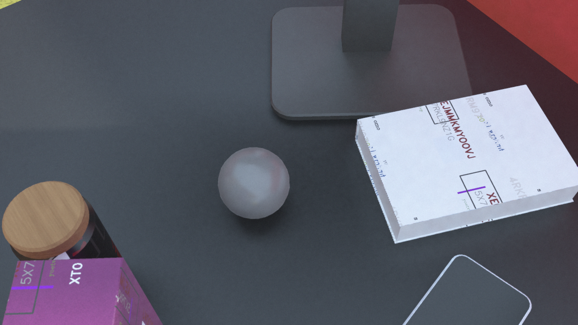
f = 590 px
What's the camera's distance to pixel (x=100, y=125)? roughly 63 centimetres
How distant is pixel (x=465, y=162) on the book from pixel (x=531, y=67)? roughly 19 centimetres
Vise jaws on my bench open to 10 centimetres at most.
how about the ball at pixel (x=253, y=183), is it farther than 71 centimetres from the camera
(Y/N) N
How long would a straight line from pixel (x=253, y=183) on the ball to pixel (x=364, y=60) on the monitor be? roughly 23 centimetres
